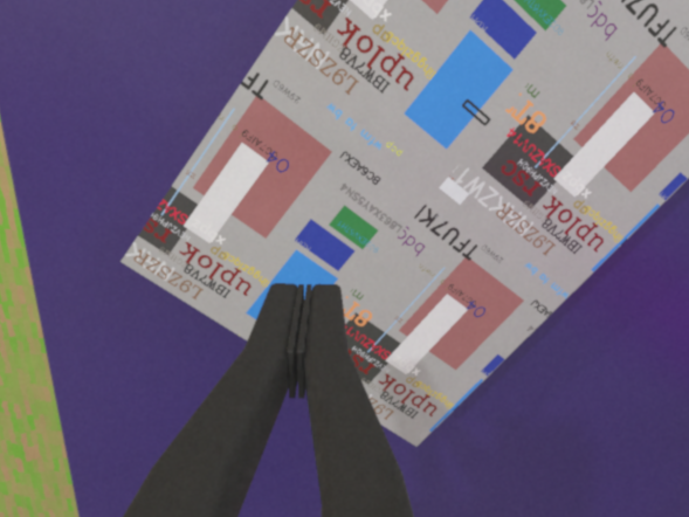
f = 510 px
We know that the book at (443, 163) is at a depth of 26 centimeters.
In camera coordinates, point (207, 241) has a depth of 27 centimeters.
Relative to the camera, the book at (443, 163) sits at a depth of 26 centimeters.
